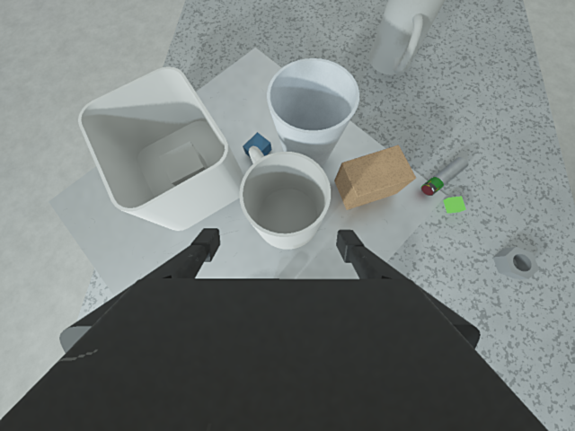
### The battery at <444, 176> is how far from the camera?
11 inches.

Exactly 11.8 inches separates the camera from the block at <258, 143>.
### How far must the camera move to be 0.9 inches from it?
10.9 inches.

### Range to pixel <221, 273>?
10.7 inches.

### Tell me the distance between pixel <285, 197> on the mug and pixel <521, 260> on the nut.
11.7 inches.

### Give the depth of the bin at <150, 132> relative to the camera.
12.1 inches.

